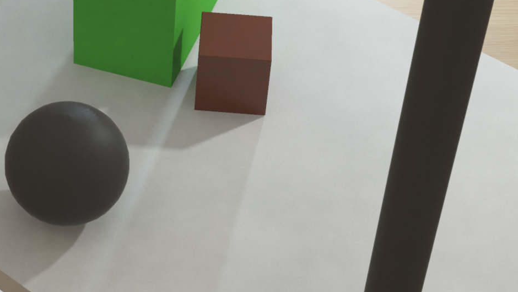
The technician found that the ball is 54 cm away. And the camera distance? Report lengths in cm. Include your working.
Depth ≈ 54.0 cm (your figure)
So the depth is 54.0 cm.
